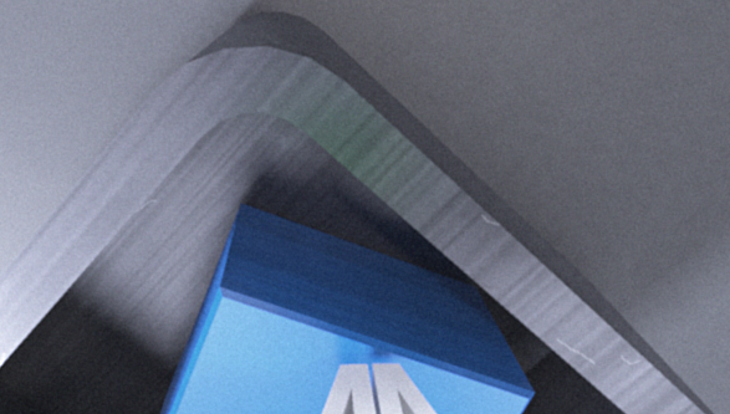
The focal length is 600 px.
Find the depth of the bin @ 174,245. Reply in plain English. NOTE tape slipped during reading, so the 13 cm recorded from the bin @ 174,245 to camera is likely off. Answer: Close to 14.8 cm.
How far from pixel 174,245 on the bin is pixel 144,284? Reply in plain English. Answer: The distance is about 1.4 cm.
